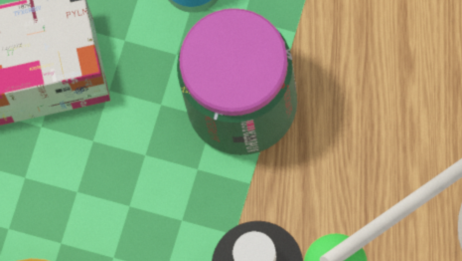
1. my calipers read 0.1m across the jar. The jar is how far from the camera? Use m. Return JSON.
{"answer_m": 2.56}
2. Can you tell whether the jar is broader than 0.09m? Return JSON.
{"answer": true}
